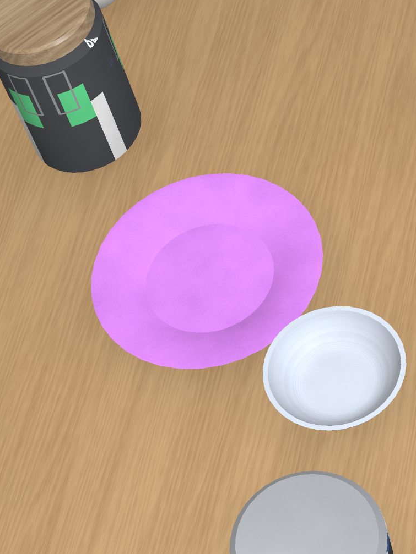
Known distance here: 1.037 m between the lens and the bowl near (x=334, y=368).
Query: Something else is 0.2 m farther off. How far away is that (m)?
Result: 1.237 m
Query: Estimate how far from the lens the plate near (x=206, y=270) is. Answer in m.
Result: 1.105 m
